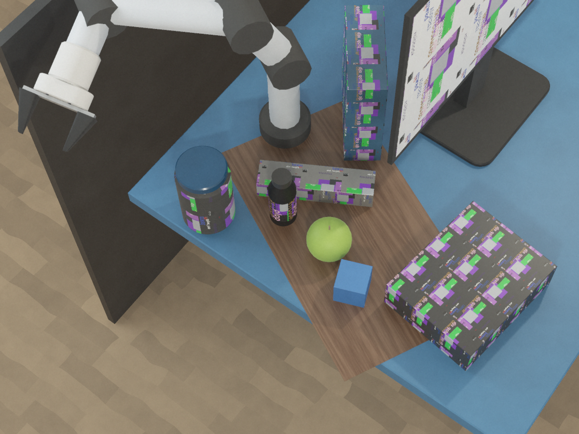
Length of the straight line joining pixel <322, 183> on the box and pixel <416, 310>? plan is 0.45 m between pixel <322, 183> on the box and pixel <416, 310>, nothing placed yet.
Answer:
Approximately 0.26 m.
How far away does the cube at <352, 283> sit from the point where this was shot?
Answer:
Approximately 1.56 m.
